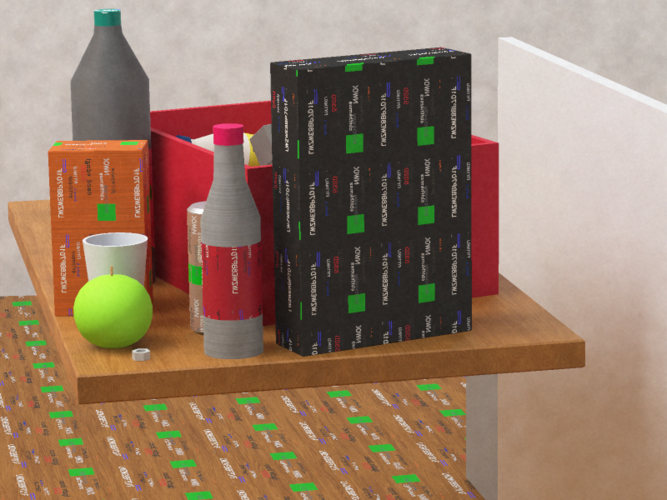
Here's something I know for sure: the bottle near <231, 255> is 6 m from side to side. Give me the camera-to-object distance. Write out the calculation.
6 m can't be right, so I'll go by the picture.
Actual size ≈ 5.9 cm
Endpoints: (201, 242), (260, 240)
Size in pixels = √((260 − 201)² + (242 − 240)²) = 59 px
Focal length ≈ 2320 px
Distance = focal length × actual size / size in pixels = 2320 × 5.9 / 59 = 232.0 cm
